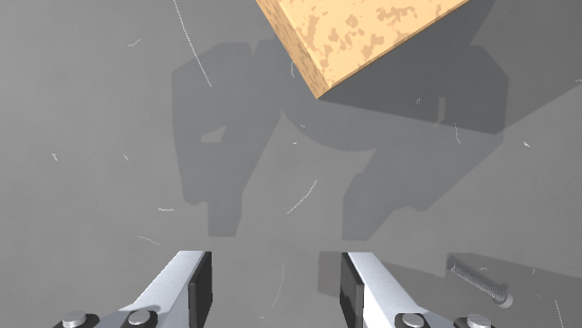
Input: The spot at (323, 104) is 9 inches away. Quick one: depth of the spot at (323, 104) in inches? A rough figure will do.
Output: 9 inches.
